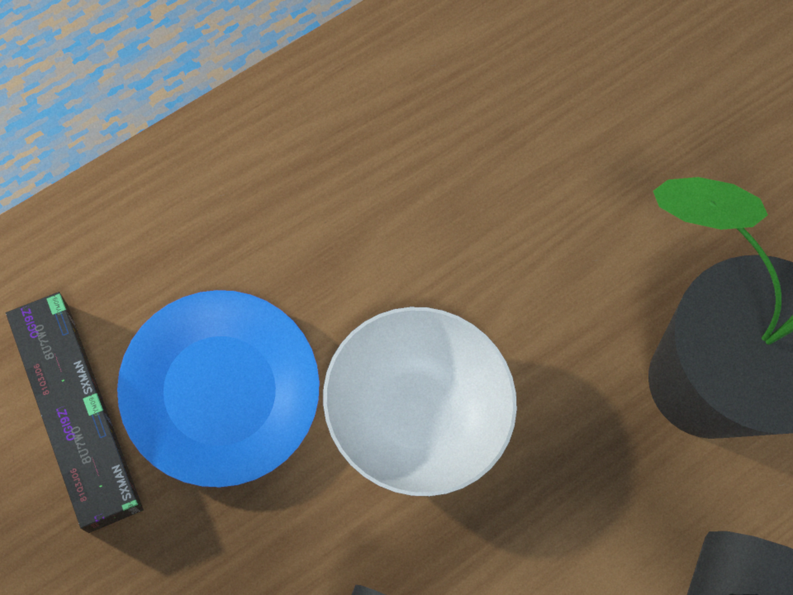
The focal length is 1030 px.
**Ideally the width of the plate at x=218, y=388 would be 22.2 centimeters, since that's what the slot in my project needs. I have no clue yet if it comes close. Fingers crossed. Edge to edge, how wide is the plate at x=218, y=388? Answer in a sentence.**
I'd put it at 17.6 centimeters.

